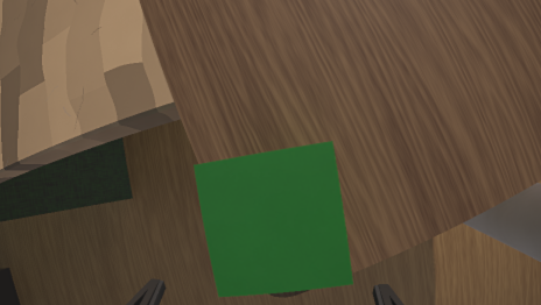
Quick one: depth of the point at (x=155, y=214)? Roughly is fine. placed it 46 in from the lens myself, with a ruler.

It's 46 in away.

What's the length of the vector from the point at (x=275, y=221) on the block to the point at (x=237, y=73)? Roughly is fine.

Straight line: 3 in.

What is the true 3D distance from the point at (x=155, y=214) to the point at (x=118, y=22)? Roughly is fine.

Straight line: 44 in.

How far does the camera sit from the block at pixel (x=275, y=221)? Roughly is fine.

Depth: 4 in.

